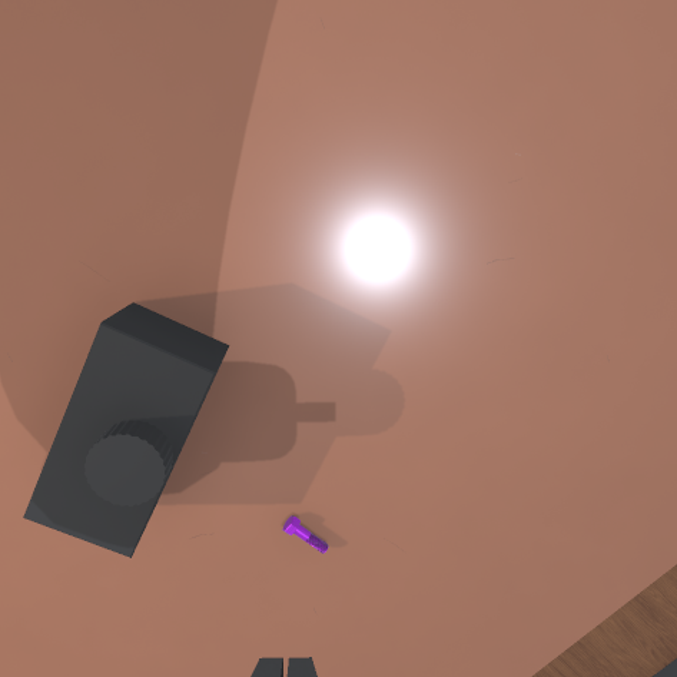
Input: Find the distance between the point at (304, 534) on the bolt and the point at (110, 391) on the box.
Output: 5.2 in
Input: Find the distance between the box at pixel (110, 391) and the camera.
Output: 9.5 in
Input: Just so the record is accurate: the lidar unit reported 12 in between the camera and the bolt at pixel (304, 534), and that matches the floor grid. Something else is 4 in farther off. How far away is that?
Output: 16 in
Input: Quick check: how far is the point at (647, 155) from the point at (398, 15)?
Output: 5.2 in
